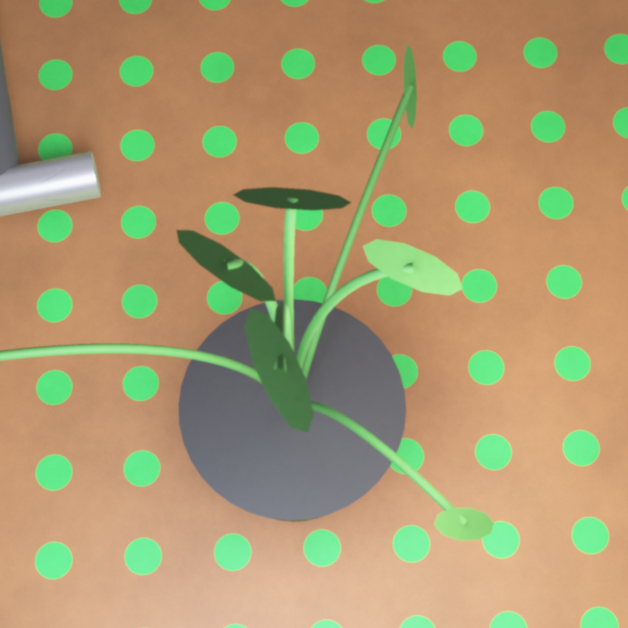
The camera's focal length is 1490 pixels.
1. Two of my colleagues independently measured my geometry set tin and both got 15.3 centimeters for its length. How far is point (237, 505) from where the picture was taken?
approximately 72.3 centimeters
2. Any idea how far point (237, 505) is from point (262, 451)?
approximately 2.9 centimeters
